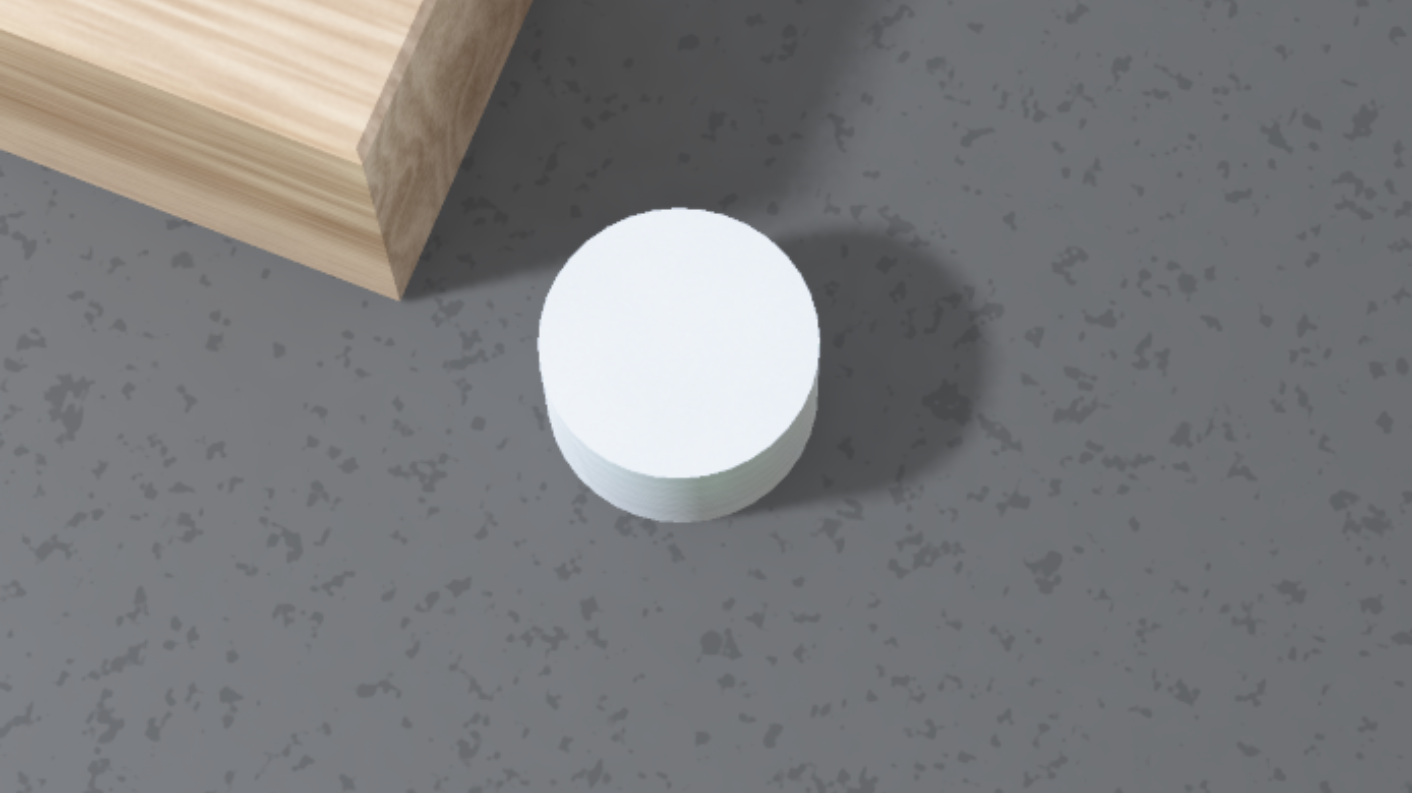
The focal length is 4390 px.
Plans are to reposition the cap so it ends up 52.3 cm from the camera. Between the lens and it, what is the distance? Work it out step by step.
Physical span: about 3.6 cm
Edge pixels: (543, 378), (818, 352)
Apparent span = sqrt((818 - 543)^2 + (378 - 352)^2) = 276 px
Distance from the camera = focal length * physical span / apparent span = 4390 * 3.6 / 276 = 57.3 cm
